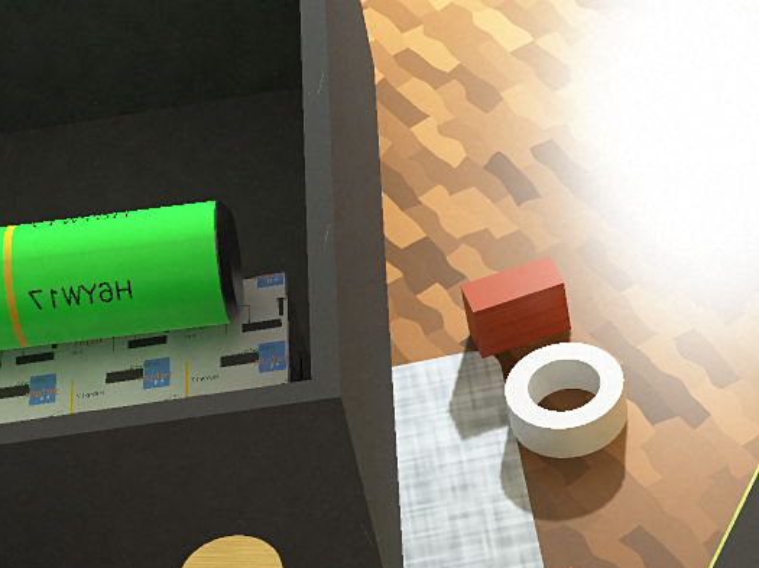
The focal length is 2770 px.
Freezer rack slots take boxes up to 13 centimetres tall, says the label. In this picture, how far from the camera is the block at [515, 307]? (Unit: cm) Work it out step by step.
Physical size ≈ 4.5 cm
Edge pixels: (468, 323), (564, 291)
Apparent size = √((564 − 468)² + (323 − 291)²) = 101 px
Depth = focal length × physical size / apparent size = 2770 × 4.5 / 101 = 123.4 cm
